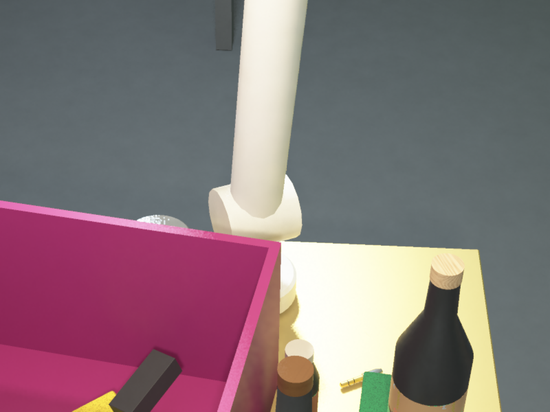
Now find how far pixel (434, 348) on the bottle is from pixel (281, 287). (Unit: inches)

13.9

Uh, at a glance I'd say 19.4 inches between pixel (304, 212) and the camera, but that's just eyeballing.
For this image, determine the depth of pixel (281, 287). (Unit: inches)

54.4

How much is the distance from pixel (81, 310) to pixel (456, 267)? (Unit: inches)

18.3

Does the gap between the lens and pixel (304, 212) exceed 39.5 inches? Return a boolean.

True

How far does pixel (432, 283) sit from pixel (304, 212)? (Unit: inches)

62.5

